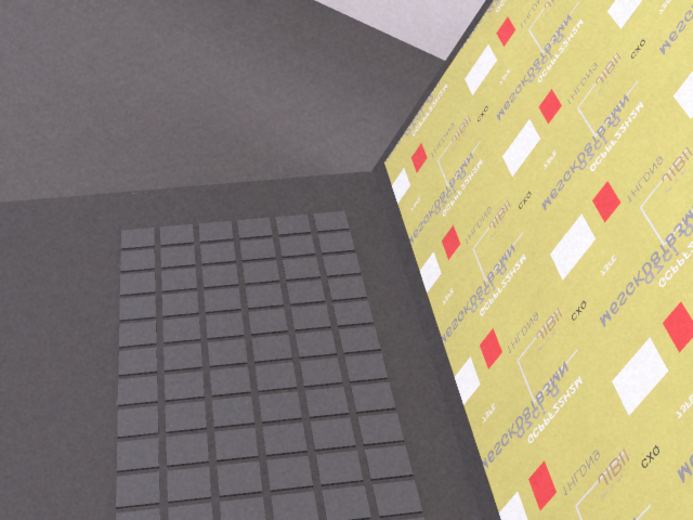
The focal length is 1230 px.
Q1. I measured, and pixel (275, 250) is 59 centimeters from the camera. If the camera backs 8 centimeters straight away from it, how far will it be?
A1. 67 centimeters

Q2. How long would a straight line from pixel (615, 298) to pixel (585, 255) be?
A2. 3 centimeters

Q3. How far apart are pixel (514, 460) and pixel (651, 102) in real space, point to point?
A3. 13.9 centimeters

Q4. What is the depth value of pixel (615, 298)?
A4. 42.4 centimeters

